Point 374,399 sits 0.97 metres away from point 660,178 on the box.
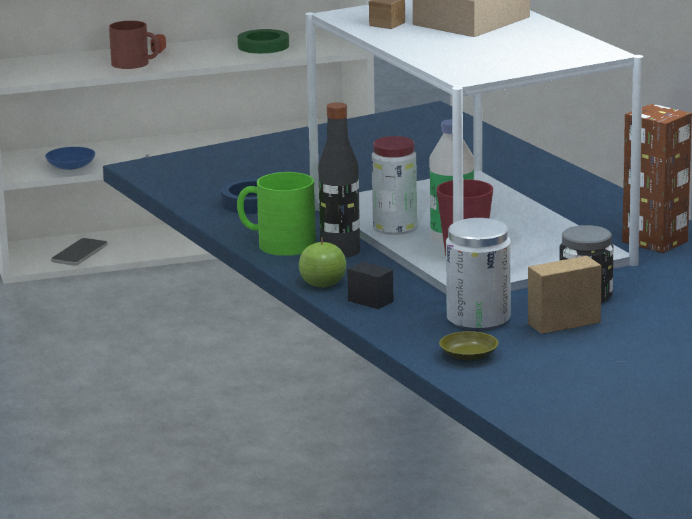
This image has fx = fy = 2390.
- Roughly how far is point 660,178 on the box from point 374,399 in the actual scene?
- 0.97 metres
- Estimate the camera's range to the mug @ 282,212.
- Roughly 2.88 metres
